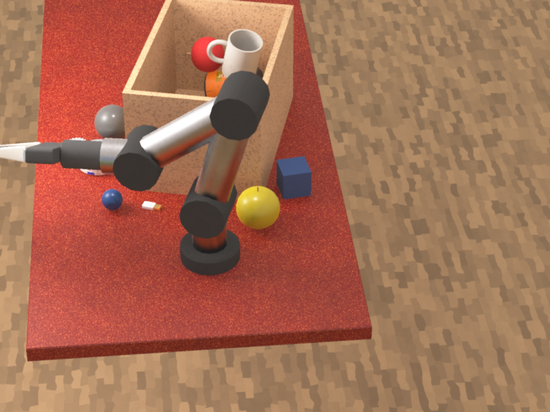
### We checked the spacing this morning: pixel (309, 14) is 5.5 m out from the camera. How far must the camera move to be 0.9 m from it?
4.6 m

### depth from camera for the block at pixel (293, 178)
~3.12 m

